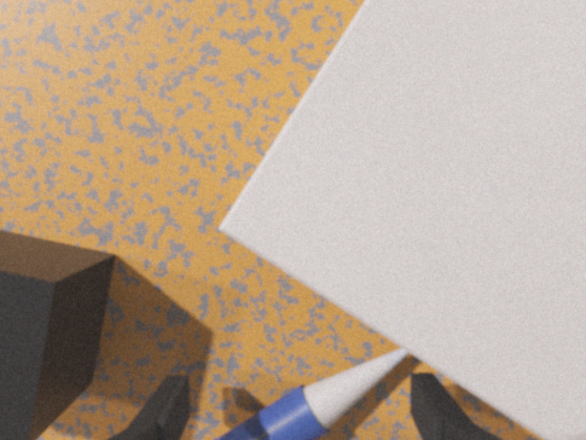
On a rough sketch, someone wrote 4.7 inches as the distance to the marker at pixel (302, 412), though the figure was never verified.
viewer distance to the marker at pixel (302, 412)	6 inches.
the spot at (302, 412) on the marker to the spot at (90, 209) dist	3.4 inches.
